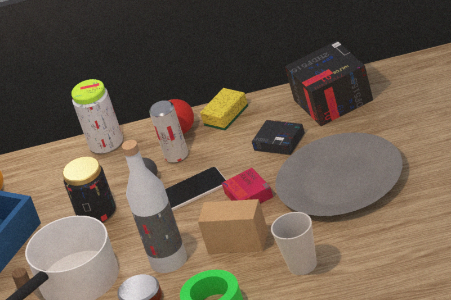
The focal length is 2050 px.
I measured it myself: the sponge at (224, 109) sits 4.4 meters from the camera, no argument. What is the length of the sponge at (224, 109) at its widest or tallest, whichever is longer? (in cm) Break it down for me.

Depth = 440.0 cm (your figure)
Edges: (208, 126), (240, 91)
Size in the image = sqrt((240 - 208)^2 + (126 - 91)^2) = 47 px
Physical size = depth * size in the image / focal length = 440.0 * 47 / 2050 = 10.1 cm
